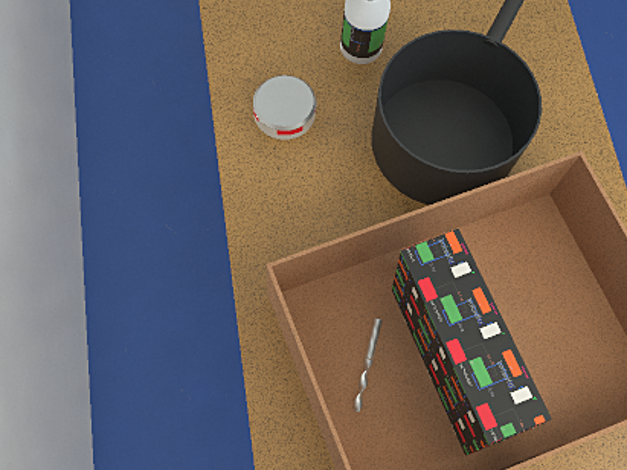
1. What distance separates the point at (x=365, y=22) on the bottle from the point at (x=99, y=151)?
approx. 0.907 metres
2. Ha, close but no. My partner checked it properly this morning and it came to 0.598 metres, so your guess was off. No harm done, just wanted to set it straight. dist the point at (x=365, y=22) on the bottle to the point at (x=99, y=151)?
0.598 metres
